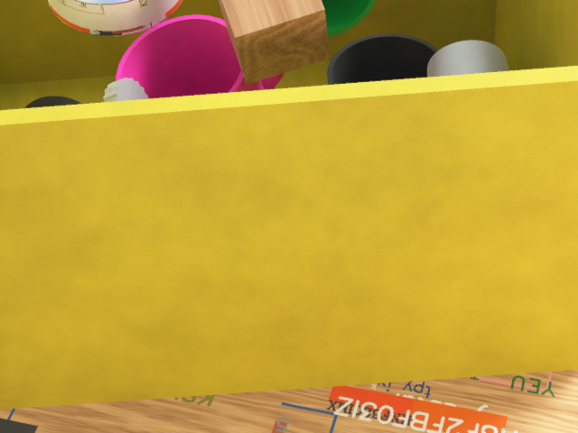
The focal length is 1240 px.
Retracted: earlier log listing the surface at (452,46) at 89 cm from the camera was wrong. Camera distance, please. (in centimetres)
70.5 cm
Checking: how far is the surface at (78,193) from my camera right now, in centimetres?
59.2 cm
